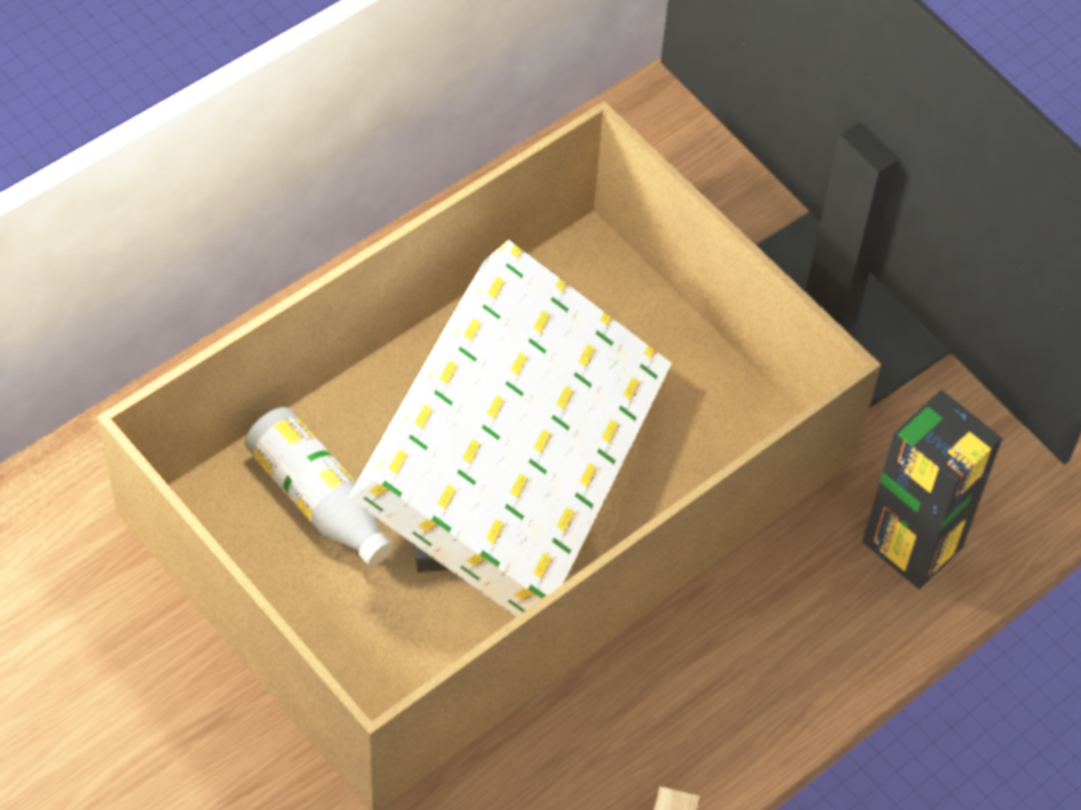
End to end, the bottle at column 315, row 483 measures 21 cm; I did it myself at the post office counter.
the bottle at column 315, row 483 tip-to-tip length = 21 cm
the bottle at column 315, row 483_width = 6 cm
